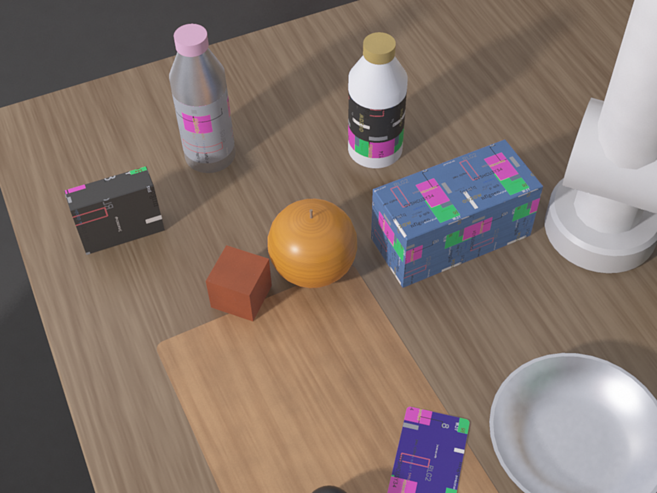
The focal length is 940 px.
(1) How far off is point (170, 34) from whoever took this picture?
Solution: 80.2 in
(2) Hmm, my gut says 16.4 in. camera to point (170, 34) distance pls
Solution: 80.2 in
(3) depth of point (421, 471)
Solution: 30.4 in
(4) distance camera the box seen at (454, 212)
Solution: 33 in
